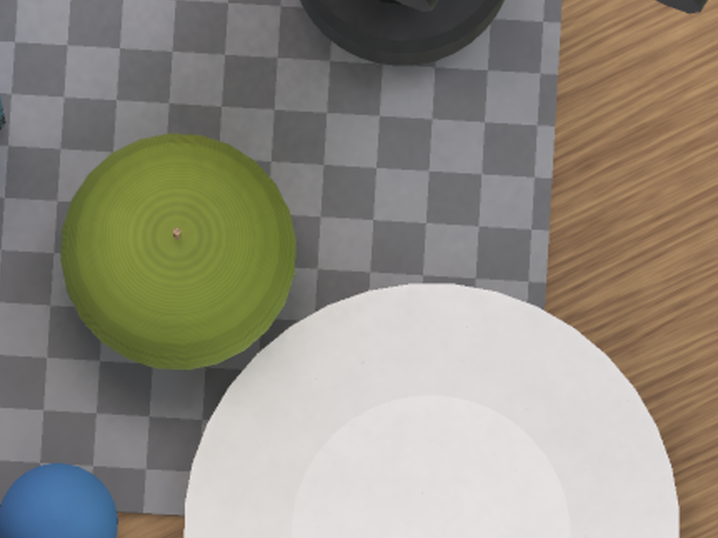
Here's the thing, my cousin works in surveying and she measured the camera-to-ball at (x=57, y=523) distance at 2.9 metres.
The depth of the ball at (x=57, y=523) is 2.9 metres.
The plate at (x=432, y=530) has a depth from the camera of 2.9 metres.
